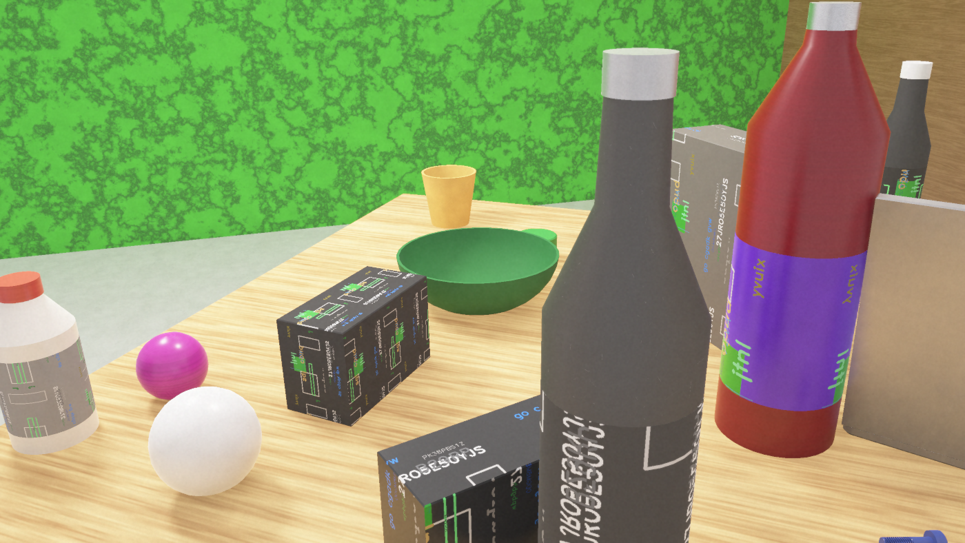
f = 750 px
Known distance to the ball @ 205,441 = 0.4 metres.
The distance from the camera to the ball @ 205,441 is 0.4 metres.
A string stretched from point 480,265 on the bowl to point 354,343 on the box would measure 0.261 metres.
